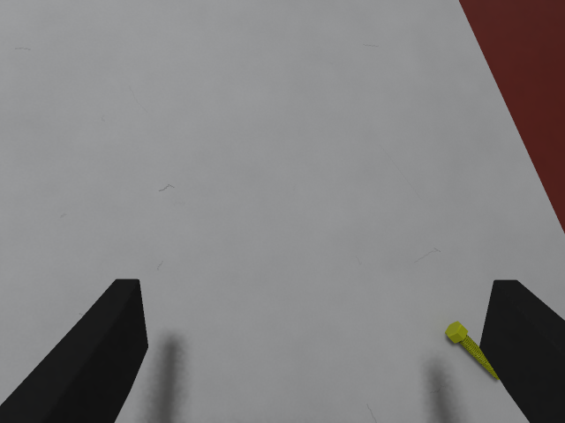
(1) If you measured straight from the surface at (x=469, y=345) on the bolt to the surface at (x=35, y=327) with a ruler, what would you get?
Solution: approx 167 millimetres
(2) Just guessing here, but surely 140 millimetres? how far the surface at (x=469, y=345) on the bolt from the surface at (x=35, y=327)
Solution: They're about 167 millimetres apart.
